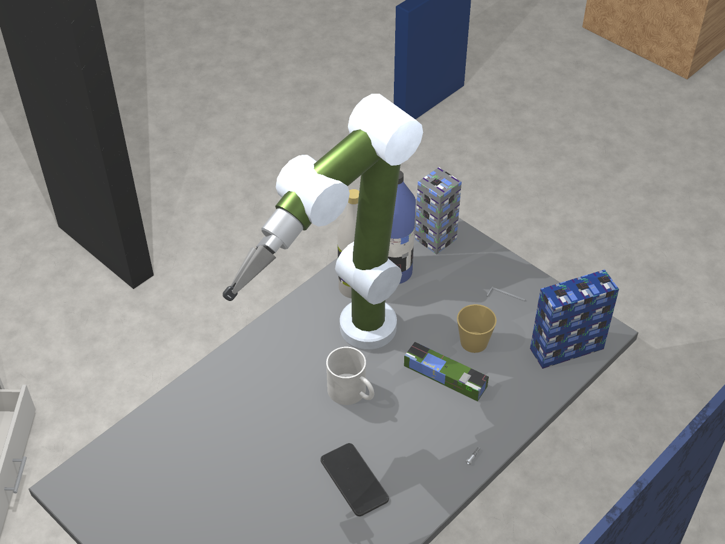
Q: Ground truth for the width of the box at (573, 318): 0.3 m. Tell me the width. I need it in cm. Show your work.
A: True span = 30.0 cm (your figure)
No estimate is needed, so the answer is 30.0 cm.
